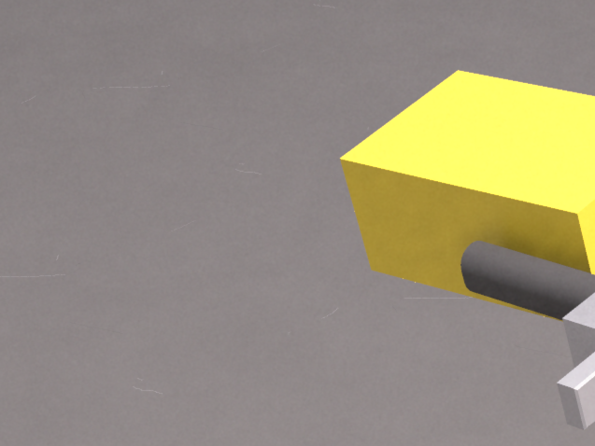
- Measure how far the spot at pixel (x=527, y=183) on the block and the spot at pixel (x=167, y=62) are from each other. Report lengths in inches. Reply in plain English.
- I'd say 30.3 in.
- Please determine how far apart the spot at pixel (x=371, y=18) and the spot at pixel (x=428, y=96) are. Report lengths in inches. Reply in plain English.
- approx 29.3 in
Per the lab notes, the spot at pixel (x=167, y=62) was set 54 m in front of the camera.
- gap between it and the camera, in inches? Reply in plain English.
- About 53.6 in, going by the photo. Is 54 m a typo?
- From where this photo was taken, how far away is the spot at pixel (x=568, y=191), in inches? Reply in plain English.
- Its depth is about 23.4 in.
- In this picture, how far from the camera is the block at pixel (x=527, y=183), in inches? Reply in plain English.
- It's 23.8 in away.
